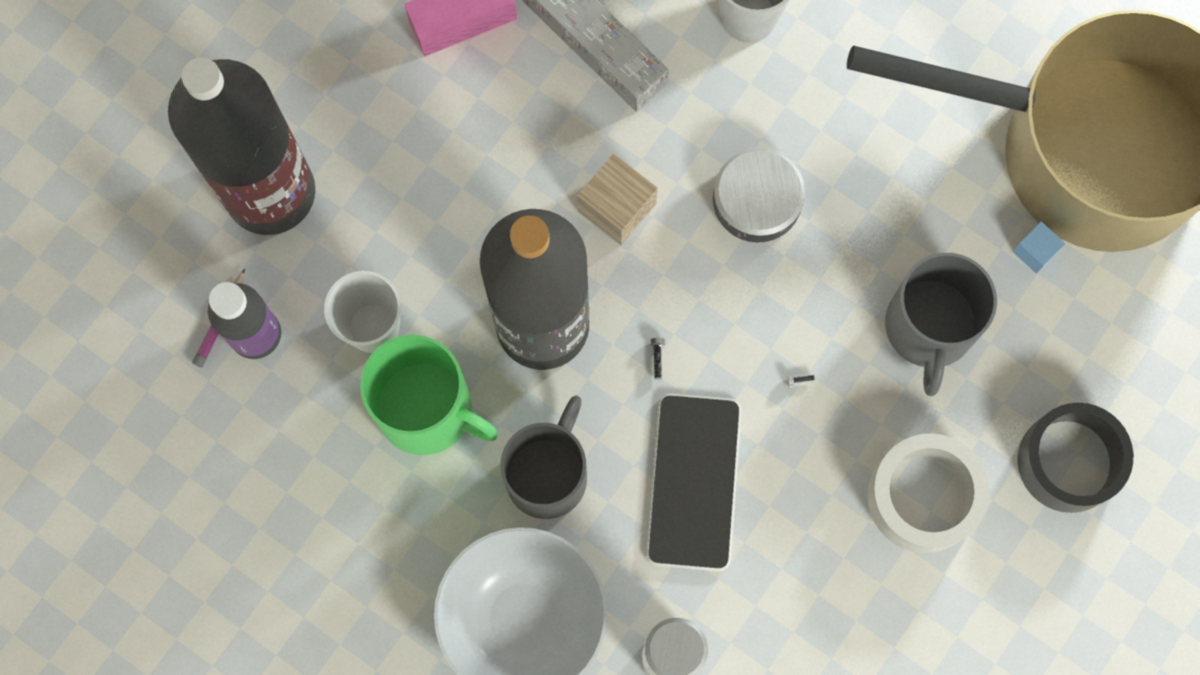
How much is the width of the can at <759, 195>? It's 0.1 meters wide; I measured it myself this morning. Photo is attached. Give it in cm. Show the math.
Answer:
Real span ≈ 10.0 cm (as stated)
Answer: 10.0 cm
